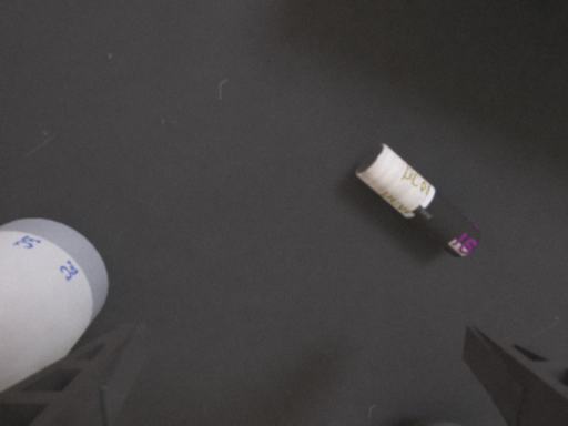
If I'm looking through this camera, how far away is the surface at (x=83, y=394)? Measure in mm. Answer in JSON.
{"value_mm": 82}

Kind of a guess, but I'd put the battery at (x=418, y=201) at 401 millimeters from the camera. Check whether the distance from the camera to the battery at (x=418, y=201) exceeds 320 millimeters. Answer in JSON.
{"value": false}

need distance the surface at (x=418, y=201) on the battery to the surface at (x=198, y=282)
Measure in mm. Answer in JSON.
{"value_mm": 90}

